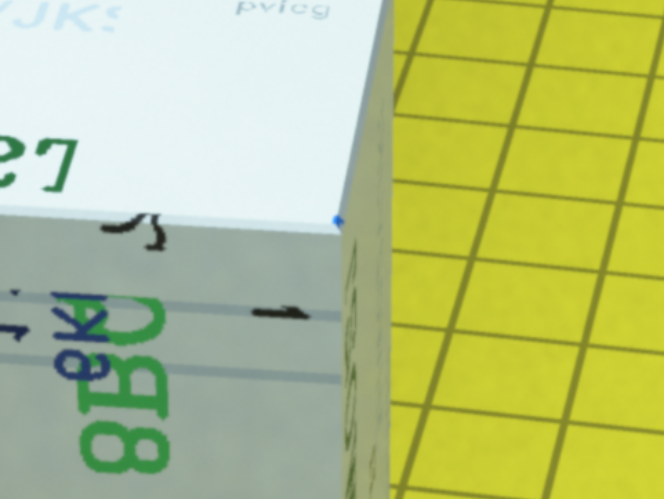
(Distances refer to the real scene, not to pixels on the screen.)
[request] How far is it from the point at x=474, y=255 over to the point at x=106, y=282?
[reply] 37.2 cm
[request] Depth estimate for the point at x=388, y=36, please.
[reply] 47.6 cm
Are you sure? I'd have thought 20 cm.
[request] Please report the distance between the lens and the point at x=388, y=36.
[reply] 47.6 cm
